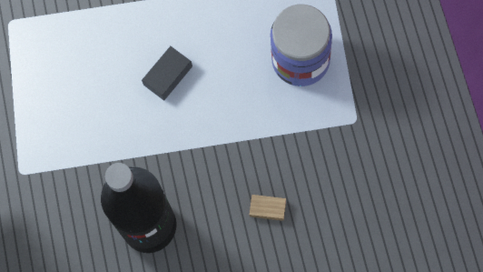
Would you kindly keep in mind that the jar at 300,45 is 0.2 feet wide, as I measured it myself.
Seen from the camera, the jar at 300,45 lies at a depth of 3.9 feet.
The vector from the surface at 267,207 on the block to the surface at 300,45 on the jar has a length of 0.6 feet.
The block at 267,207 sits 3.9 feet from the camera.
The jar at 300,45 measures 0.2 feet across.
